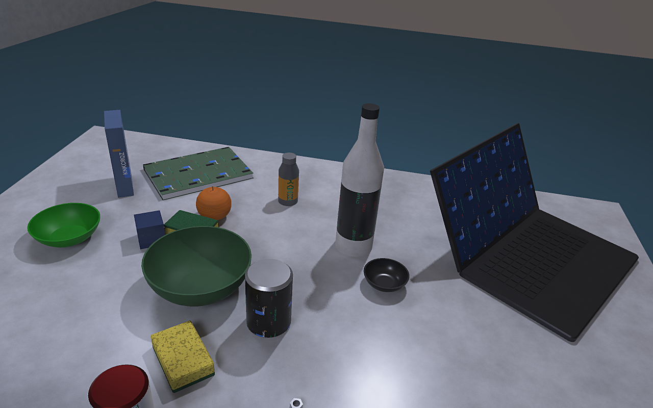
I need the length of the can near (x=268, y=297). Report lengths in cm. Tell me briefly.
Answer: Approximately 12.6cm.
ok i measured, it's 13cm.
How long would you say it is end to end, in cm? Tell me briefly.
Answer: 13cm end to end.
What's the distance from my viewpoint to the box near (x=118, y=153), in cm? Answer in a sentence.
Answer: The depth is 109.1cm.
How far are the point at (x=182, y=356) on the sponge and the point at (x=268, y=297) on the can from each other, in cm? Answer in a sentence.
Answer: I get 15.4cm.
